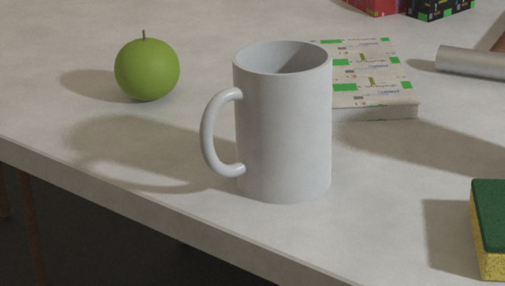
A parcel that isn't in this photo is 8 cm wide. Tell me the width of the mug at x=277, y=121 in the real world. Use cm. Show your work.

Distance from the camera ~ 63.0 cm
Edges: (201, 121), (331, 122)
Size in the image = sqrt((331 - 201)**2 + (122 - 121)**2) = 130 px
Focal length ~ 860 px
Physical size = distance from the camera * size in the image / focal length = 63.0 * 130 / 860 = 9.5 cm
